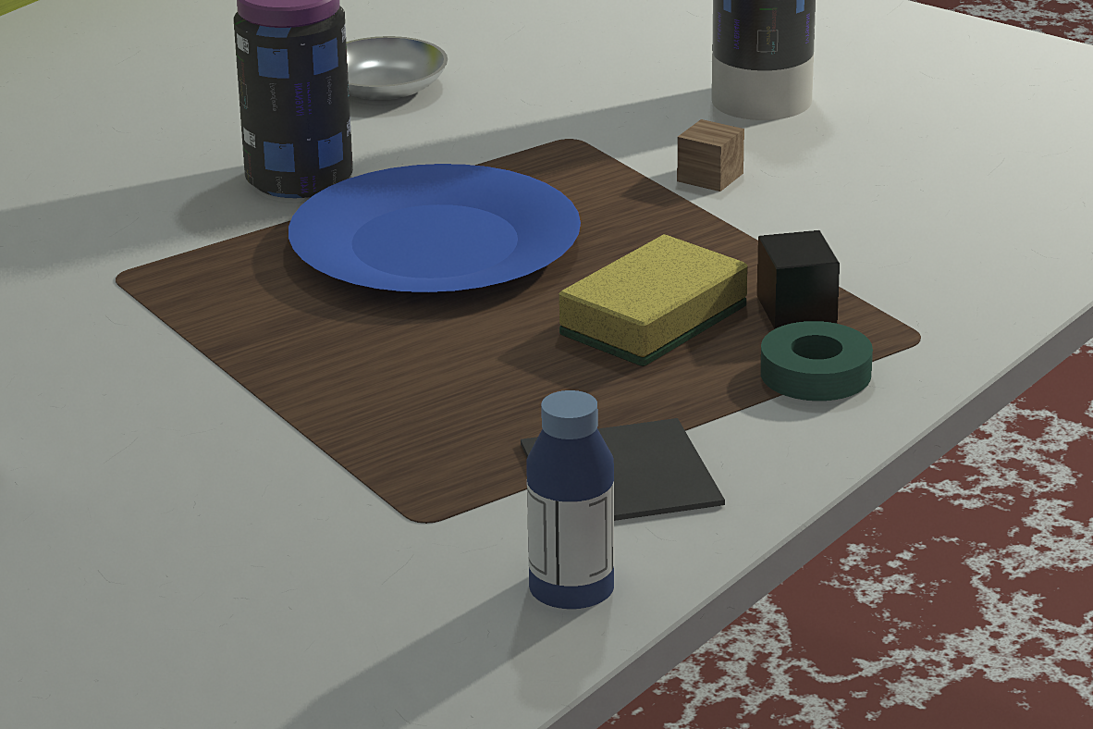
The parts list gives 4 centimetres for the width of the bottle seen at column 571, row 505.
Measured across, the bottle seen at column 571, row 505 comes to 4 centimetres.
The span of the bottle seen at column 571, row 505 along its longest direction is 11 centimetres.
